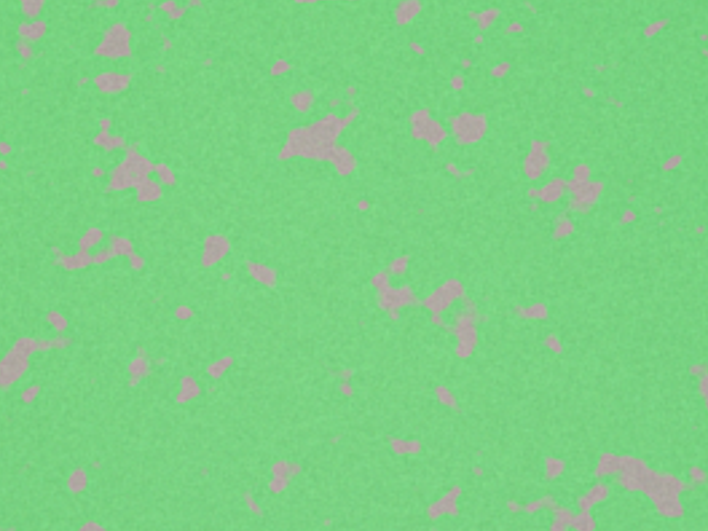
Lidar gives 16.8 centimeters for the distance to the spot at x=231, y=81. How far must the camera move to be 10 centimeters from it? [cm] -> 6.8 centimeters.
